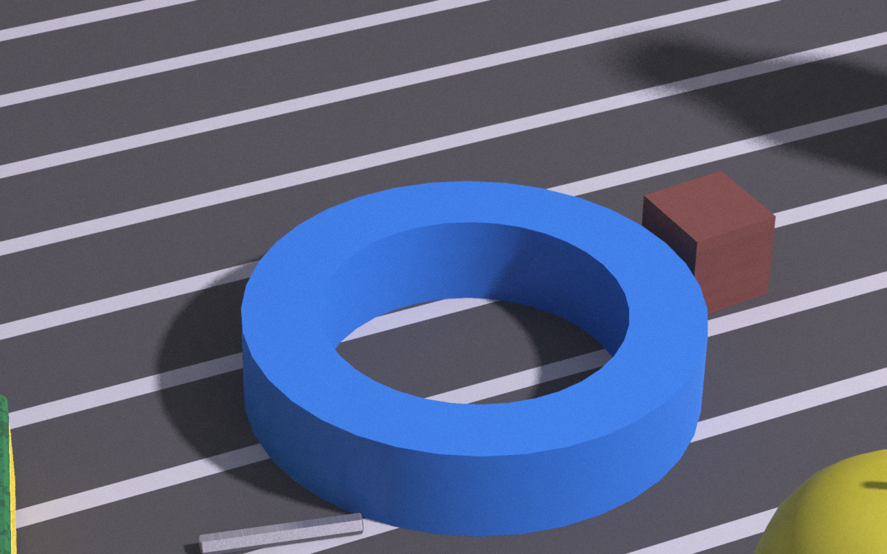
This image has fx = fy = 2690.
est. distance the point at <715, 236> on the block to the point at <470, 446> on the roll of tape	107 mm.
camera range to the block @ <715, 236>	686 mm.
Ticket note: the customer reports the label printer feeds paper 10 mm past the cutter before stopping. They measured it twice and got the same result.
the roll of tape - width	111 mm.
